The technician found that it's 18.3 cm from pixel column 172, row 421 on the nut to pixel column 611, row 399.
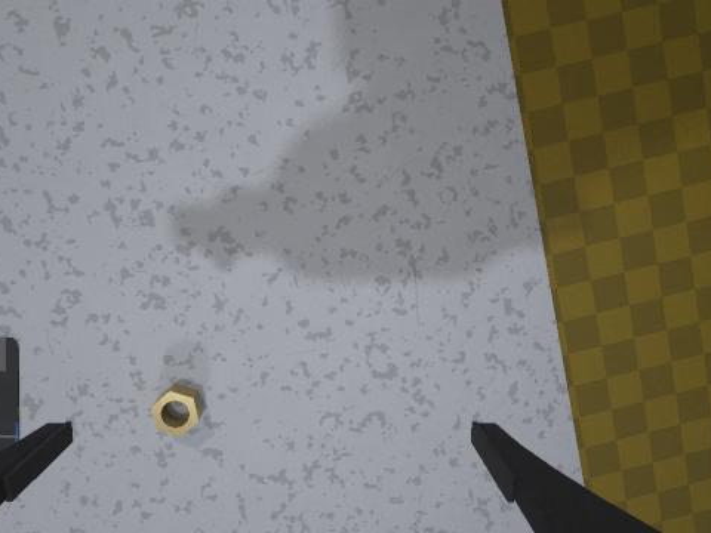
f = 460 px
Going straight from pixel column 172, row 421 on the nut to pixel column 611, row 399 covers 18.3 cm.
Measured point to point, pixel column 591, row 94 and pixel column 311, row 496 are 19.8 cm apart.
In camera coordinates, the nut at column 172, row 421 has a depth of 17.7 cm.
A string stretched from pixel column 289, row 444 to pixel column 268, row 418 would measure 1.4 cm.
